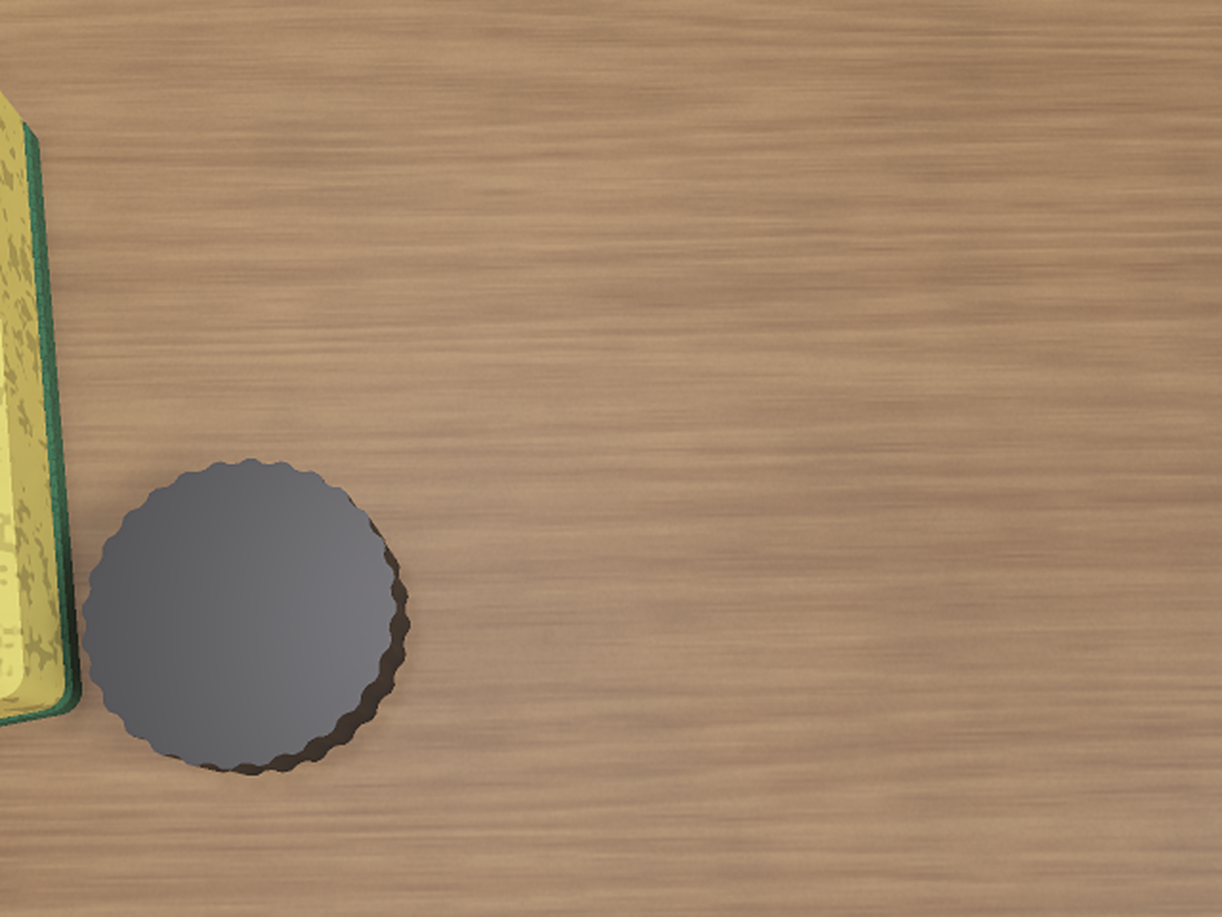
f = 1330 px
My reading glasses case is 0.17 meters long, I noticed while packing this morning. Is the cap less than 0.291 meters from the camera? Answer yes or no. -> Yes.
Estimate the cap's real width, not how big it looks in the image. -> 0.046 meters.
